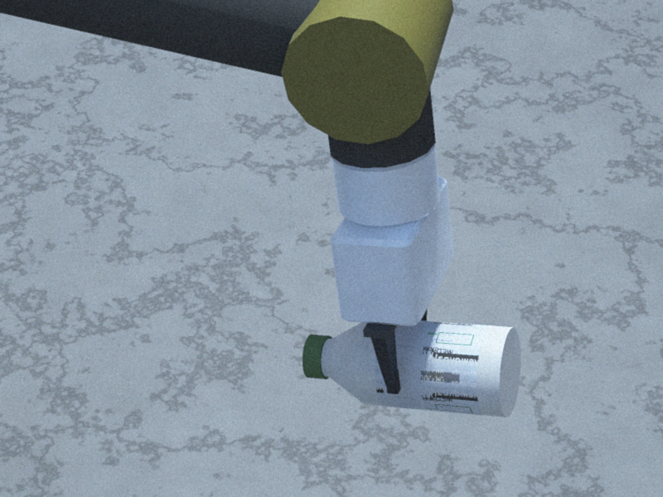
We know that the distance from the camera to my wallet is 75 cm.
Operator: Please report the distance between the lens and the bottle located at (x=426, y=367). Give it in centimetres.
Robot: approximately 104.5cm
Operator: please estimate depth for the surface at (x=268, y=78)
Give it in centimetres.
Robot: approximately 167.8cm
